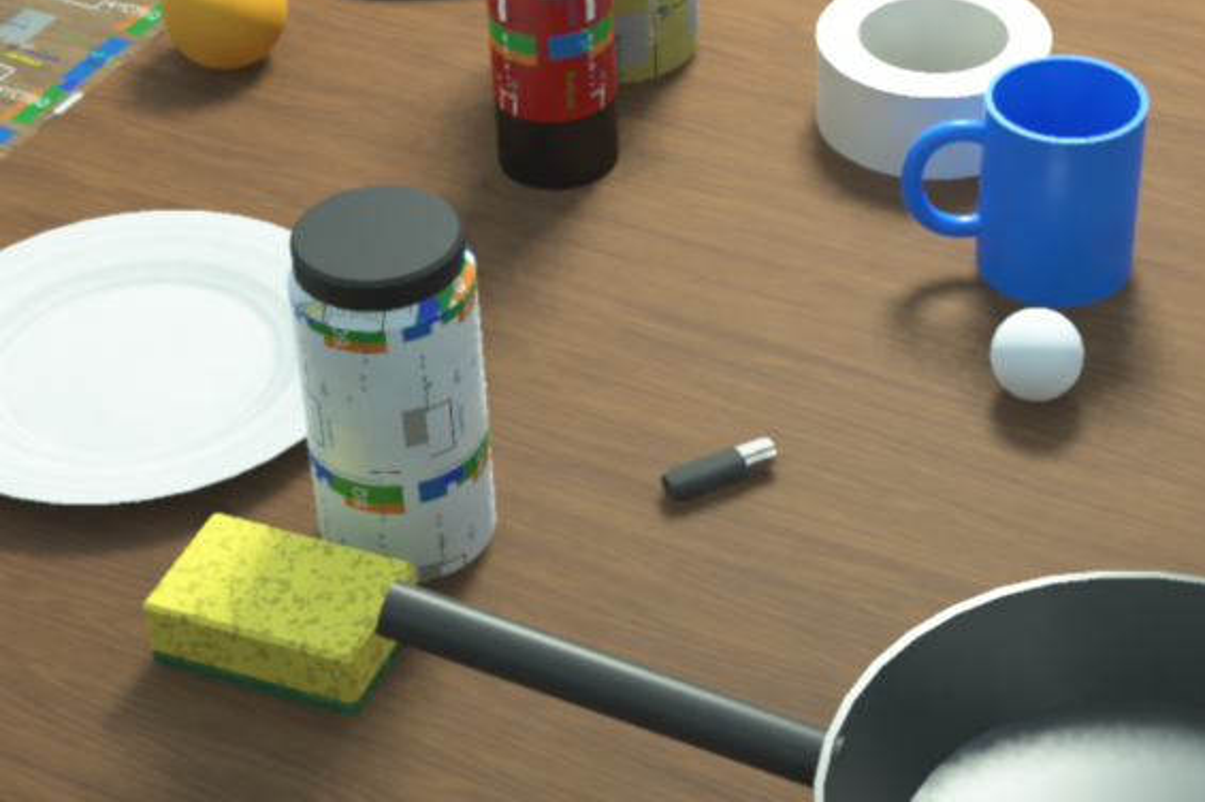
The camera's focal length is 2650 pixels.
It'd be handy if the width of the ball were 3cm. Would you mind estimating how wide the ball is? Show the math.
Depth: about 113.7 cm
Edge pixels: (992, 355), (1082, 355)
Apparent size = 1082 - 992 = 90 px
Real size = depth * apparent size / focal length = 113.7 * 90 / 2650 = 3.9 cm
